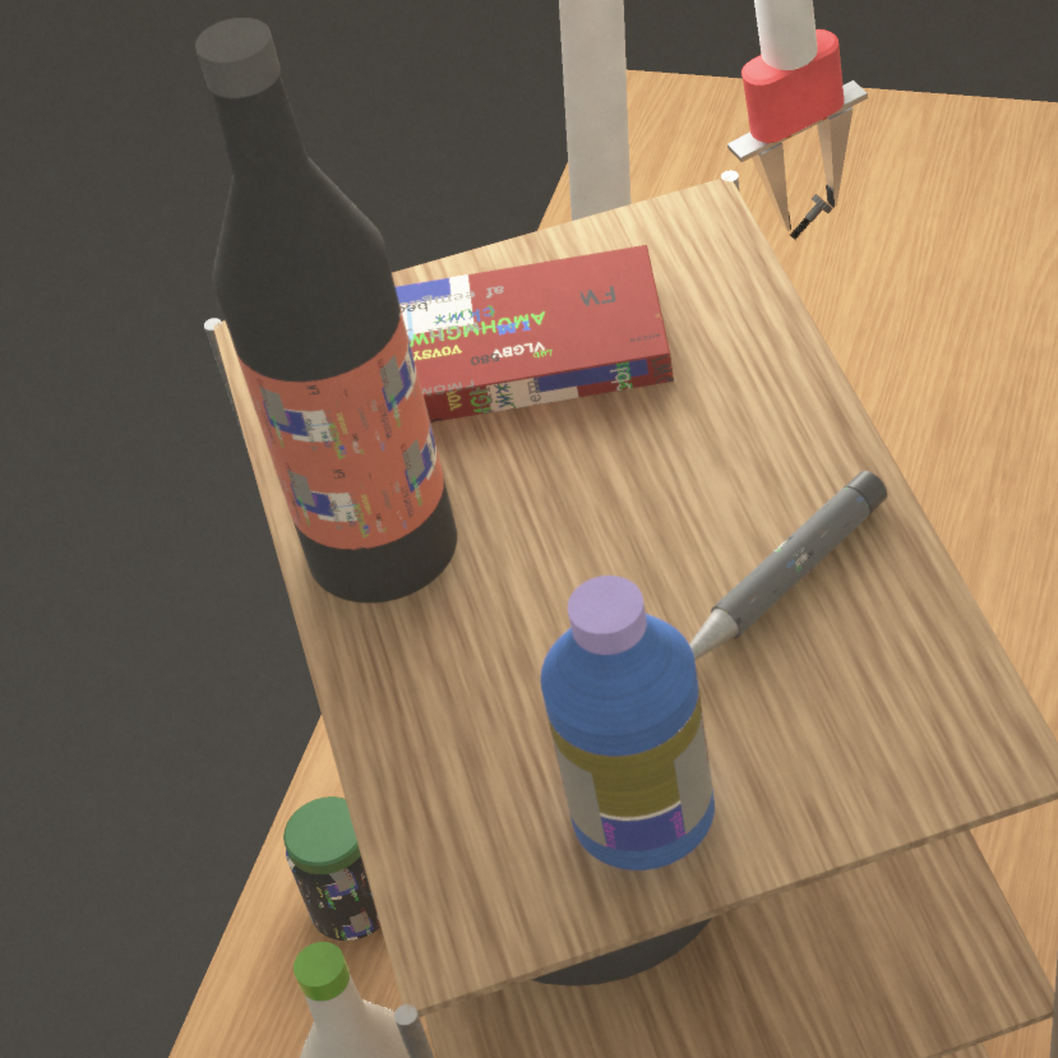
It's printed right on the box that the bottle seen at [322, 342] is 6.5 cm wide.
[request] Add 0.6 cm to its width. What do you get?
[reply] 7.1 cm
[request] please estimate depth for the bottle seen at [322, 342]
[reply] 80.2 cm
